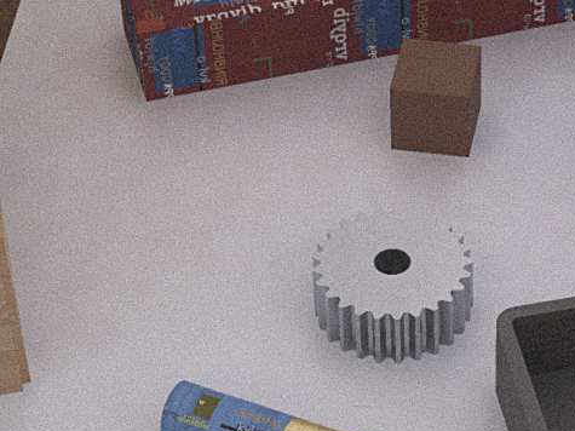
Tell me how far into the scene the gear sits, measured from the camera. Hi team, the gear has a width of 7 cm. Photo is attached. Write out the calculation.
Physical size: about 7.0 cm, as given
Endpoints: (314, 284), (472, 284)
Size in pixels = 472 - 314 = 158 px
Focal length: about 2460 px
Depth = focal length * physical size / size in pixels = 2460 * 7.0 / 158 = 109.0 cm
